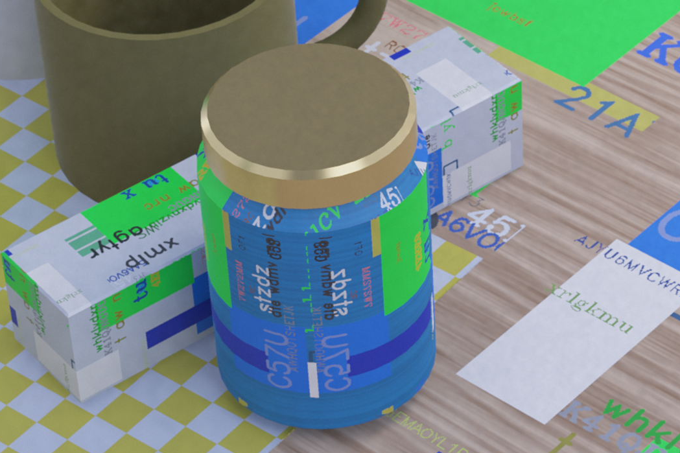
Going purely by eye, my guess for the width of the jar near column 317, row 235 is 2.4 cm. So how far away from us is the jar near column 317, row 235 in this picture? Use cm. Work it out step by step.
Actual span ~ 6.9 cm
Edge pixels: (205, 244), (431, 228)
Span in the image = sqrt((431 - 205)**2 + (244 - 228)**2) = 227 px
Focal length ~ 3000 px
Depth = focal length * actual span / span in the image = 3000 * 6.9 / 227 = 91.2 cm
